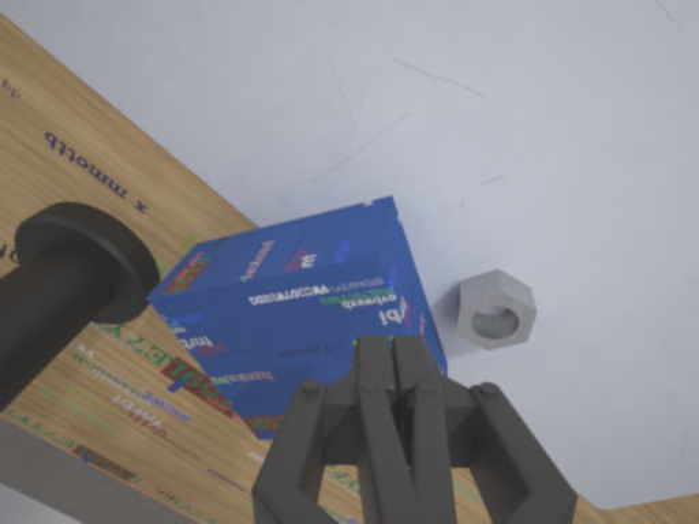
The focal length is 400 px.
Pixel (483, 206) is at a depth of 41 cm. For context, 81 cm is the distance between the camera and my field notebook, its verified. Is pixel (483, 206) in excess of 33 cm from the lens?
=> yes
